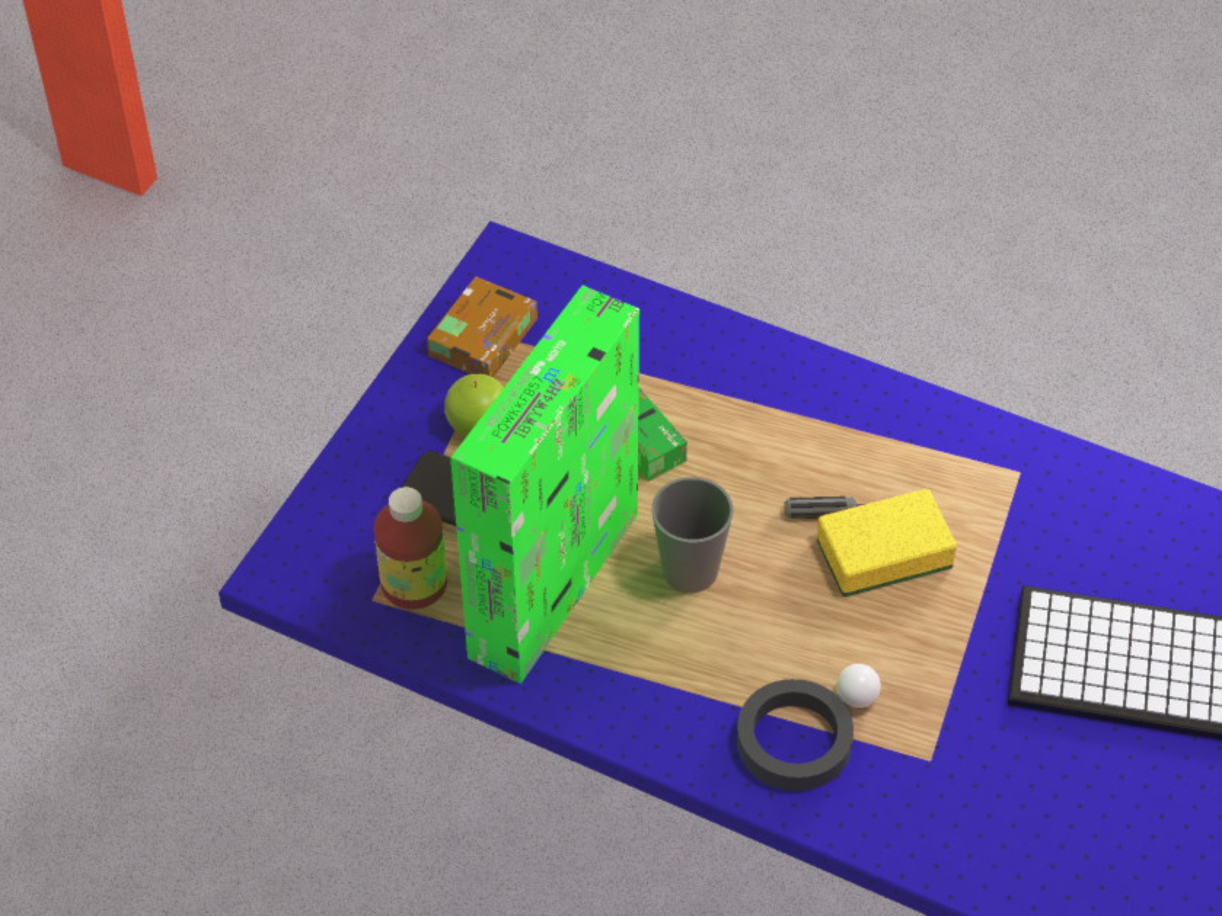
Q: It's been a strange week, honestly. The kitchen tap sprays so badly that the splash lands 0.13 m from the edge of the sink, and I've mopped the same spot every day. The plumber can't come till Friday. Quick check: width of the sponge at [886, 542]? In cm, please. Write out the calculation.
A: Distance from the camera ≈ 242.0 cm
Edge pixels: (876, 503), (897, 581)
Size in the image = √((897 - 876)² + (581 - 503)²) = 81 px
Focal length ≈ 2550 px
True size = distance from the camera · size in the image / focal length = 242.0 · 81 / 2550 = 7.7 cm
